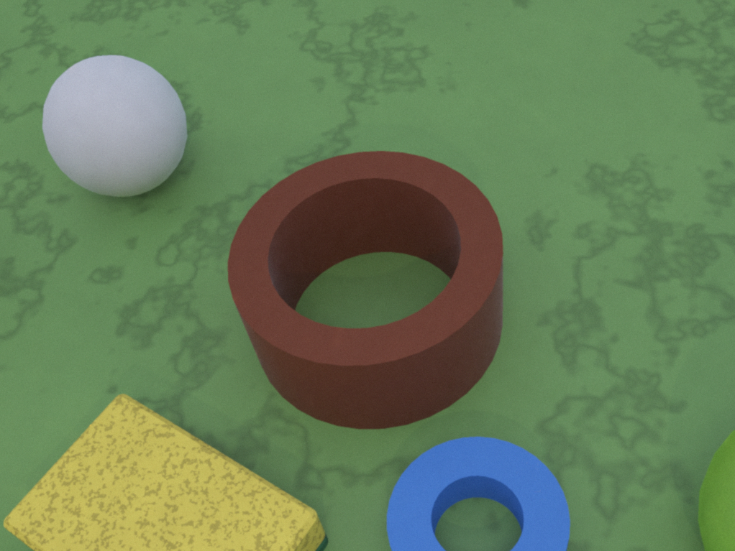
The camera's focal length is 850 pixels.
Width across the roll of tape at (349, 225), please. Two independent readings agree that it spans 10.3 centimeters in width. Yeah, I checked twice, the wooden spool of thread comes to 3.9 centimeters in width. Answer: 10.3 centimeters
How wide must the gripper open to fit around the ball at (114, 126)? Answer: 6.4 centimeters
